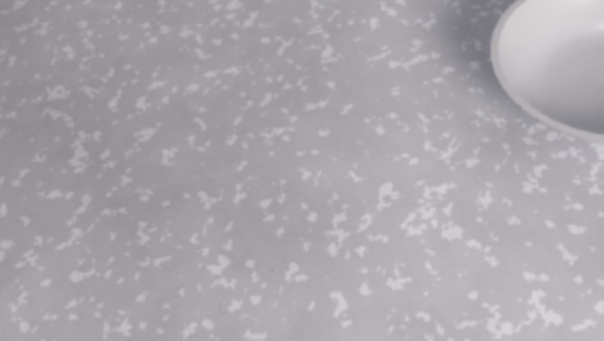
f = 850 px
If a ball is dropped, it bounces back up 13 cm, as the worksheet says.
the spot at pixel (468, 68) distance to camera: 34 cm
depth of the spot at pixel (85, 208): 32 cm
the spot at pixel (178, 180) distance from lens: 32 cm
